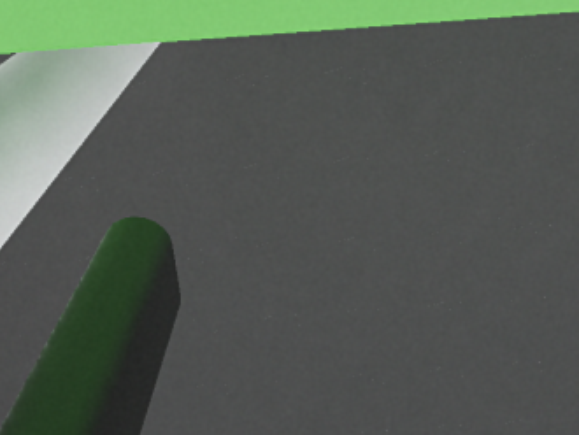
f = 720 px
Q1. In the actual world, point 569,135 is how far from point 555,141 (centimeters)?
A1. 3 centimeters.

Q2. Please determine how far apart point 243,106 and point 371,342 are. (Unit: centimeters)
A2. 58 centimeters.

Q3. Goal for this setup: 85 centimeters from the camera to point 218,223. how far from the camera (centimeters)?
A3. 138 centimeters.

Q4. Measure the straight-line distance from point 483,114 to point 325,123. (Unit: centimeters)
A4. 28 centimeters.

